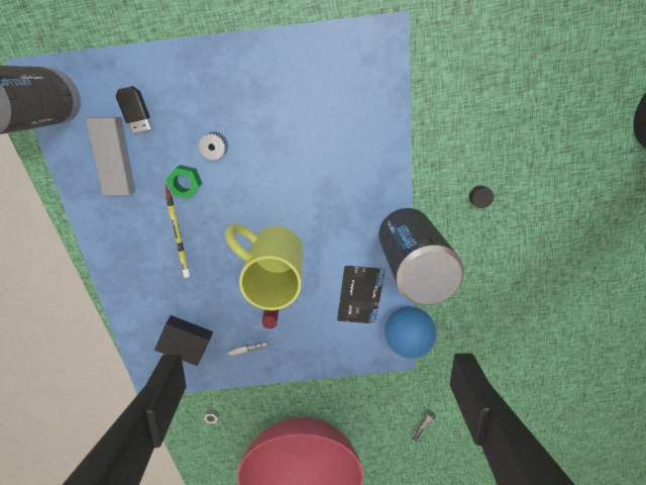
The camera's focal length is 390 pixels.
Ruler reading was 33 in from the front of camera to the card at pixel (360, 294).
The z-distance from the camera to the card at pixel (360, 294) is 33 in.
